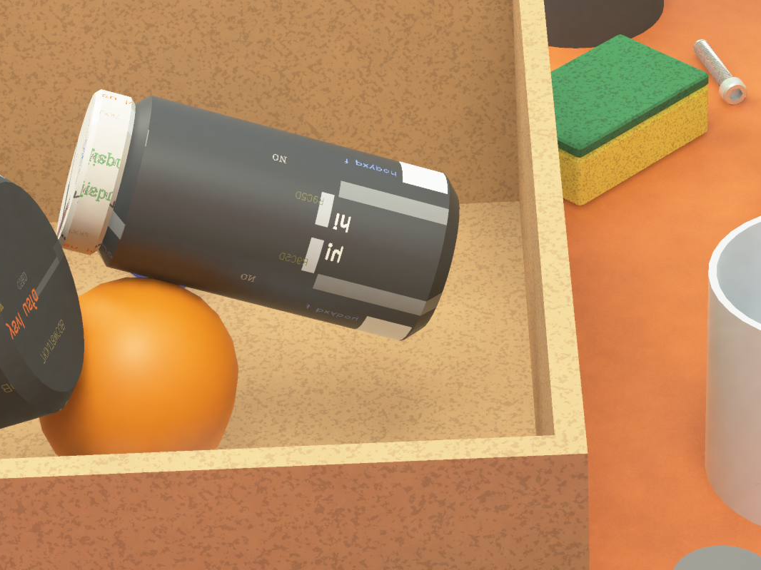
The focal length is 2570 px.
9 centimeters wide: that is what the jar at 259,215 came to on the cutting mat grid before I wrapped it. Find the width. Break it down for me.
Physical size = 9.0 cm (from the question)
There's nothing to calculate: the width is 9.0 cm.
